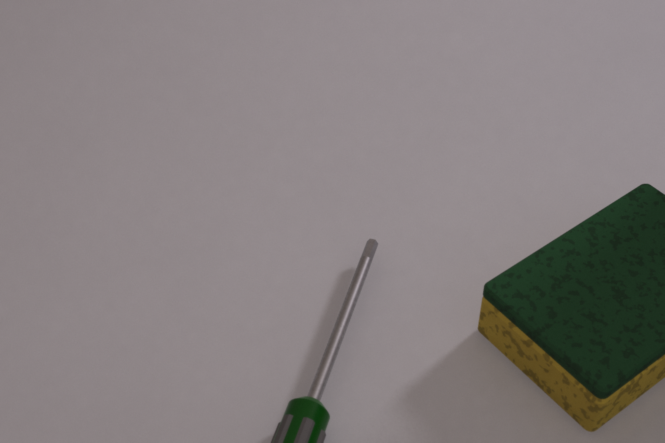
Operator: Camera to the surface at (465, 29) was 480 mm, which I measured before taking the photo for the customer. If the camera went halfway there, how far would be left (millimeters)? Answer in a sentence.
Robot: That comes to 240 mm.
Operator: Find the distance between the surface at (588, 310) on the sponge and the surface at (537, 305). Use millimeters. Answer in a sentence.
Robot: I get 17 mm.
